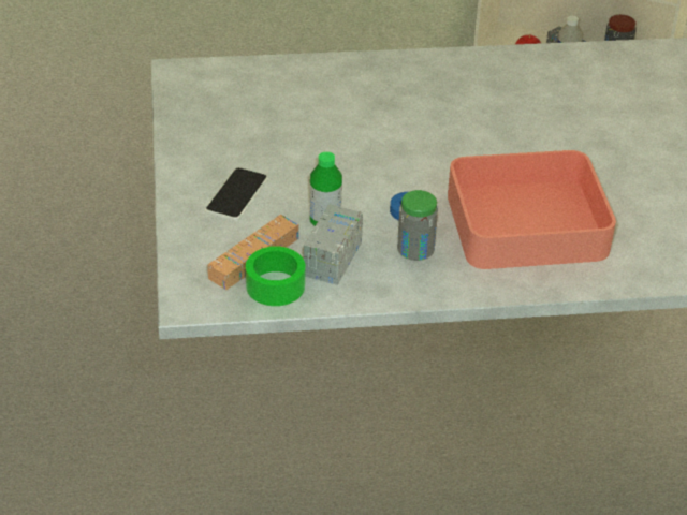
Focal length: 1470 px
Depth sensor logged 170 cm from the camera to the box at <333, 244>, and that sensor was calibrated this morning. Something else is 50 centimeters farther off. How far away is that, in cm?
220
